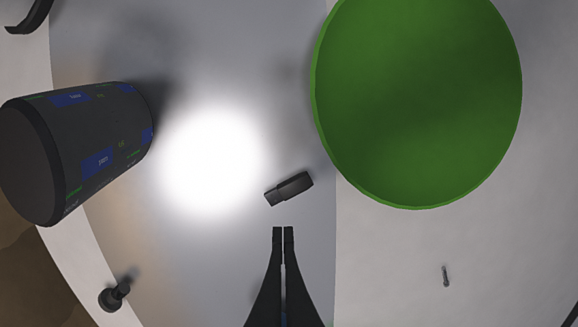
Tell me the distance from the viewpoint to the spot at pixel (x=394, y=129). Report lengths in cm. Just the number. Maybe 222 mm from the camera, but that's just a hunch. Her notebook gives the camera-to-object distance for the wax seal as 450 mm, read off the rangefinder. 19.2
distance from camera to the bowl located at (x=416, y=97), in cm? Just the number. 18.4
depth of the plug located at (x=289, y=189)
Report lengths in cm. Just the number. 20.3
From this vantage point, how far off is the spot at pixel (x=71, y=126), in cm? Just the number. 10.2
